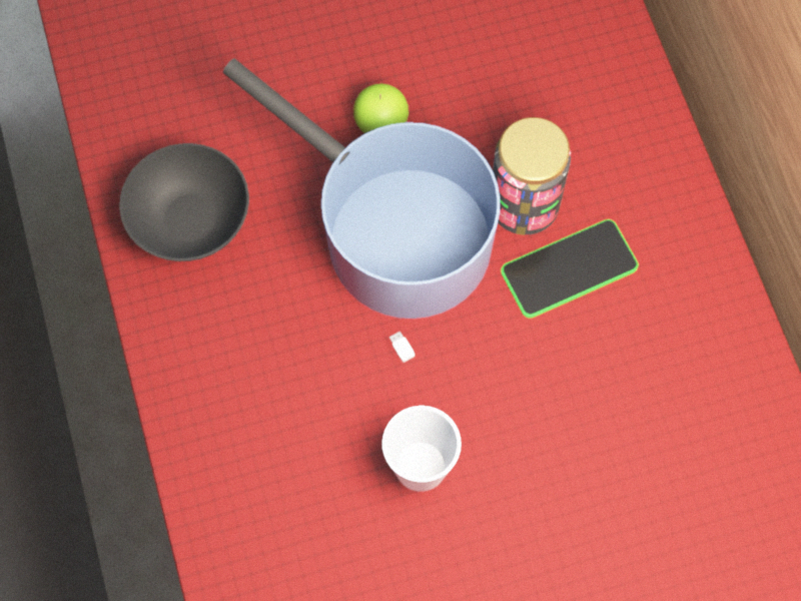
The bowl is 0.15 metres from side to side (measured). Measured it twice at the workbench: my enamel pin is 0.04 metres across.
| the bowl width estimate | 0.15 metres |
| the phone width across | 0.07 metres |
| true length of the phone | 0.15 metres |
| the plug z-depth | 1.67 metres |
